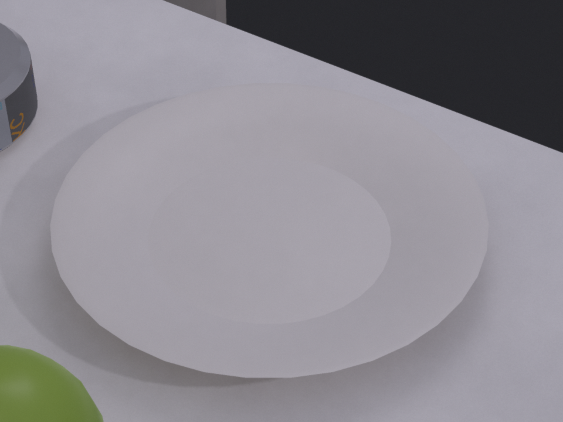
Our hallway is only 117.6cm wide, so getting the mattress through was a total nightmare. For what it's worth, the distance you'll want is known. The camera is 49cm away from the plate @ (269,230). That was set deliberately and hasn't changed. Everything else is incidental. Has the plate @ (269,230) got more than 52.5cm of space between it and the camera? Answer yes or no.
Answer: no
